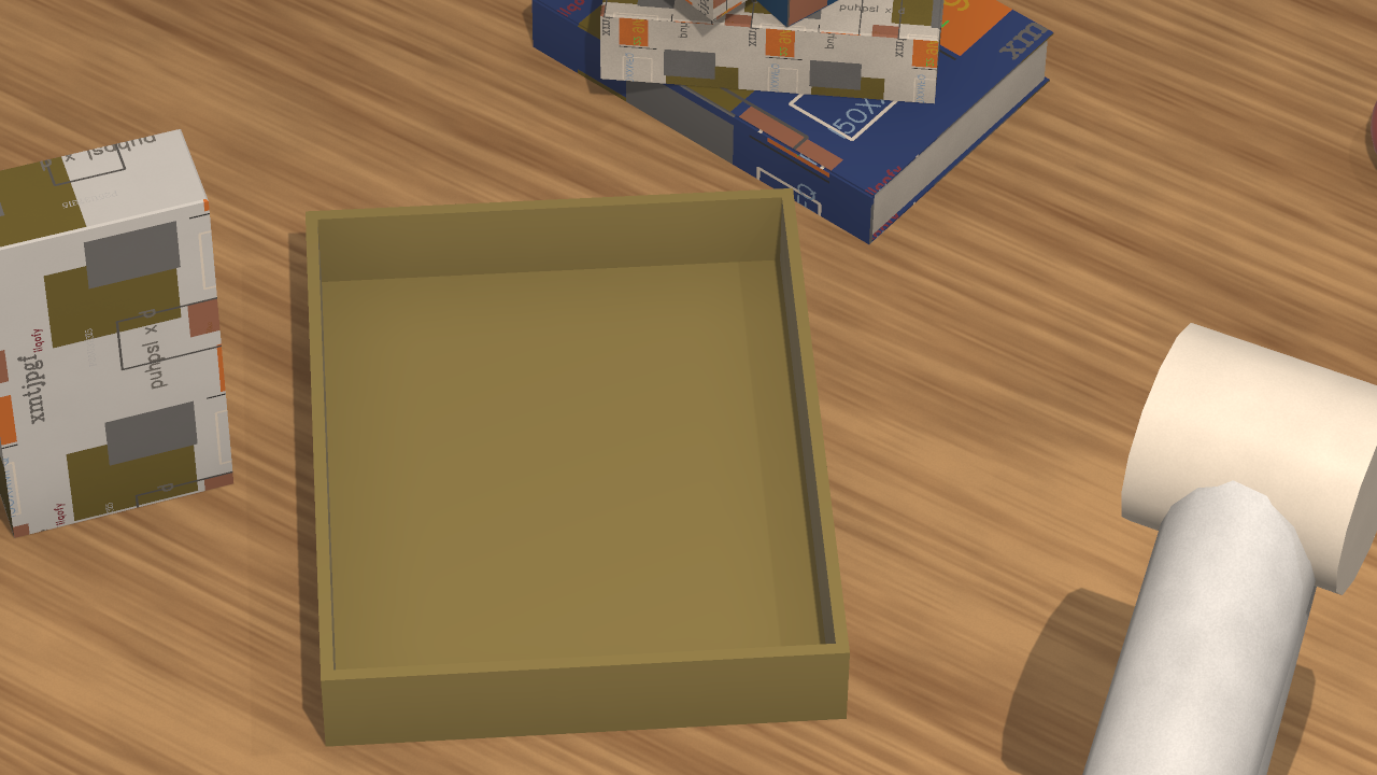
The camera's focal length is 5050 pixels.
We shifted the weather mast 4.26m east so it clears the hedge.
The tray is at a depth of 2.06m.
